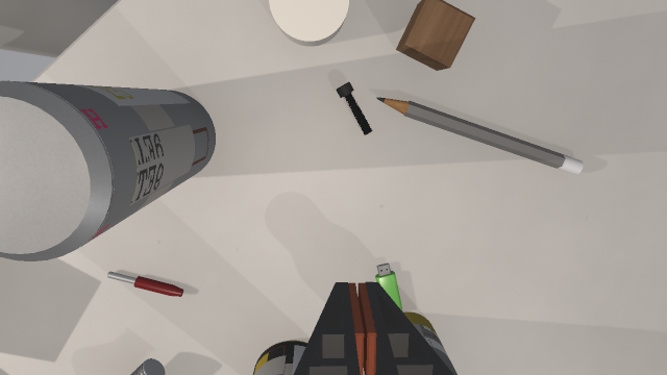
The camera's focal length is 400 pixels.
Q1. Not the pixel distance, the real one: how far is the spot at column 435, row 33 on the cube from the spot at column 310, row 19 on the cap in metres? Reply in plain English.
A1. Close to 0.066 m.

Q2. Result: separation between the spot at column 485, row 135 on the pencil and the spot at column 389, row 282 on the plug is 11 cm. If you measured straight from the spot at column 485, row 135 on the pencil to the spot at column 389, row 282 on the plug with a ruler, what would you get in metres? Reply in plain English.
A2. It comes to 0.11 m.

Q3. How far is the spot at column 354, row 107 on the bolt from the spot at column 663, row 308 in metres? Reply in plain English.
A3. 0.259 m

